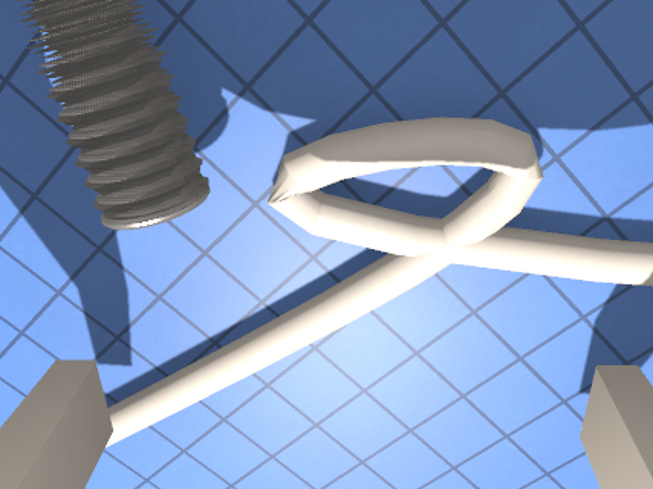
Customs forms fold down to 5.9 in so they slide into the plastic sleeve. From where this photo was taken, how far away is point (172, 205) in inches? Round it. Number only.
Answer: 3
